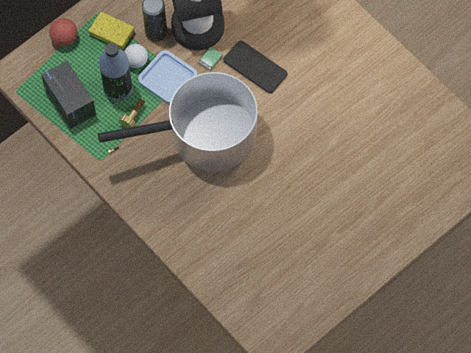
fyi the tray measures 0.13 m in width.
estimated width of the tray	0.13 m.
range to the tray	5.11 m.
